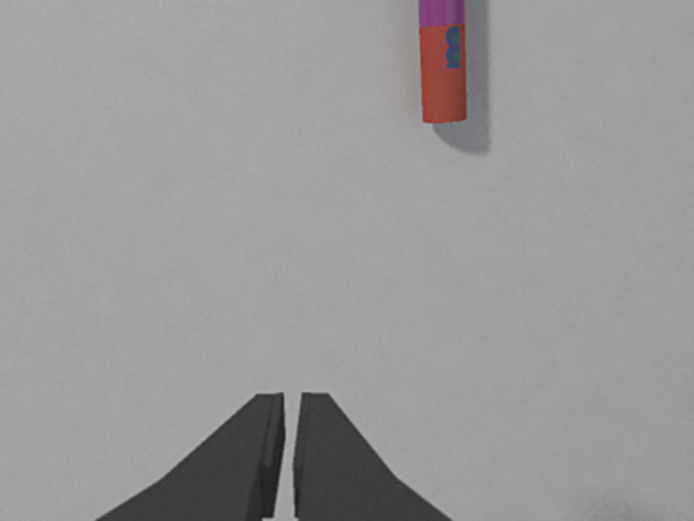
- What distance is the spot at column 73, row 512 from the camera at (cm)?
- 26.4 cm
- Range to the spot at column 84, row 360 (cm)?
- 24.2 cm
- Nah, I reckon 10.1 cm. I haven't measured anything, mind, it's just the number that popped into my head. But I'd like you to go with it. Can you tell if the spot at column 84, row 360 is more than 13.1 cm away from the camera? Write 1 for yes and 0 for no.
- 1
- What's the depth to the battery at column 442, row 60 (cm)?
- 19.2 cm
